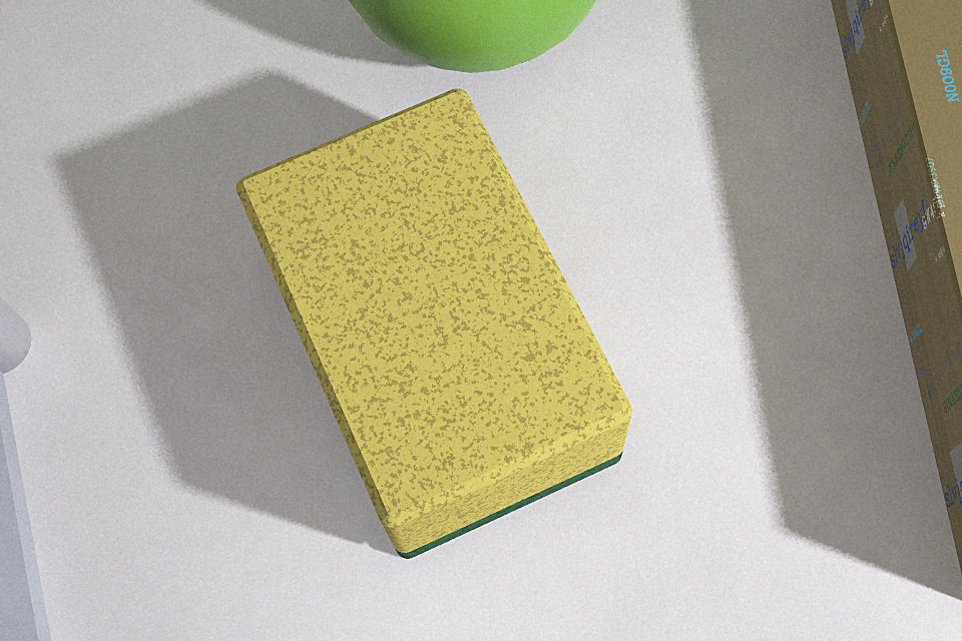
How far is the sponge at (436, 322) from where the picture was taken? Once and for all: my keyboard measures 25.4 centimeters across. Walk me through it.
Real span ≈ 5.5 cm
Edge pixels: (316, 372), (556, 263)
Apparent span = √((556 - 316)² + (372 - 263)²) = 264 px
Focal length ≈ 1320 px
Depth = focal length · real span / apparent span = 1320 · 5.5 / 264 = 27.5 cm
